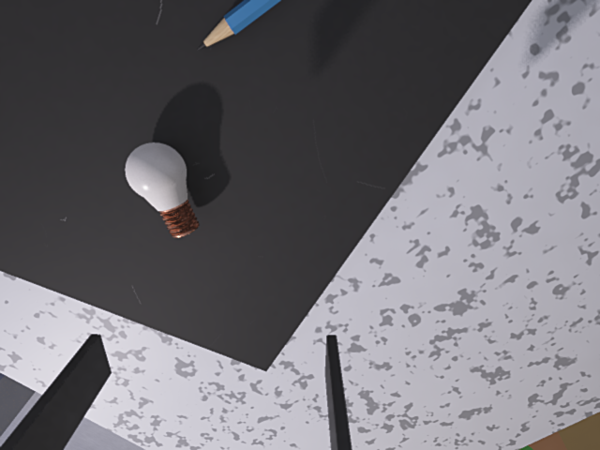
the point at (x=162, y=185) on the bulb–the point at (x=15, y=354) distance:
20.7 centimetres
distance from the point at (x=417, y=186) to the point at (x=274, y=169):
8.4 centimetres
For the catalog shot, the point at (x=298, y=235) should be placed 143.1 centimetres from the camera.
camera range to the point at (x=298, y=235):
21.4 centimetres
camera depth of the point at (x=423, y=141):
18.9 centimetres
